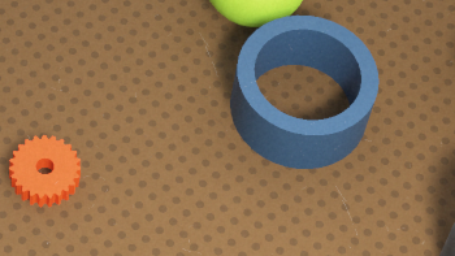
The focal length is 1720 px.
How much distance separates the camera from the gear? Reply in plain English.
It's about 120 cm away.
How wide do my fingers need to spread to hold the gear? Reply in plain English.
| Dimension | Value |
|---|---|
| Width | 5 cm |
No need to estimate: it's 5 cm.
